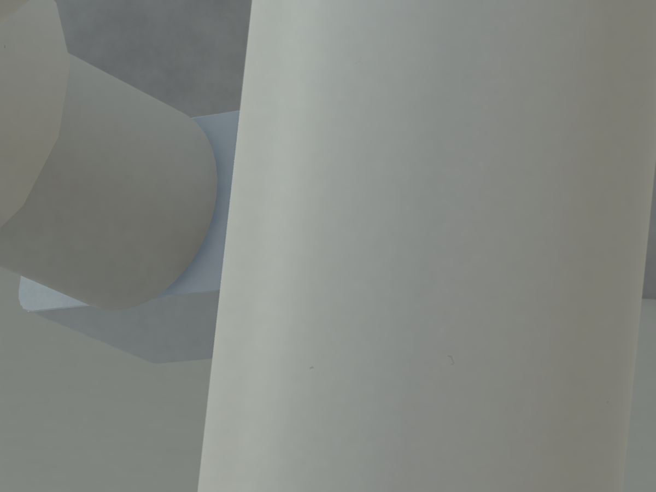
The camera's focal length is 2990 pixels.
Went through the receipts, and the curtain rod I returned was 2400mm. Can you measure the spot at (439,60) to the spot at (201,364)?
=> Close to 1857mm.
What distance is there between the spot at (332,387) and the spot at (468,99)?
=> Around 58mm.
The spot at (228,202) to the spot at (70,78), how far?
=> 61mm
